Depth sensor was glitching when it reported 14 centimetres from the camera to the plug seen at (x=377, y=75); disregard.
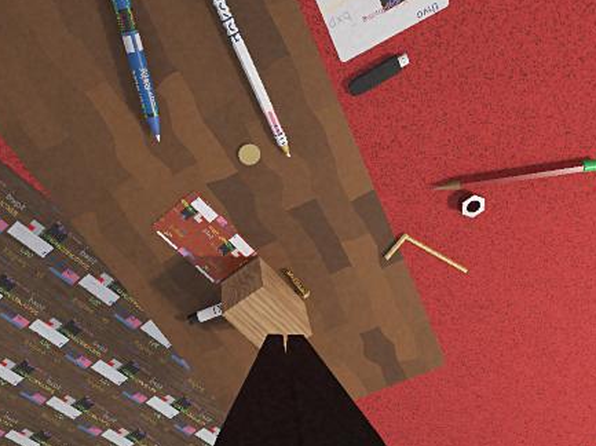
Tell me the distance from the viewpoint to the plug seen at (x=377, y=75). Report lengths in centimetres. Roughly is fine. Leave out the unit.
38
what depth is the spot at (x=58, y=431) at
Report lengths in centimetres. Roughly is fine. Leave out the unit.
156
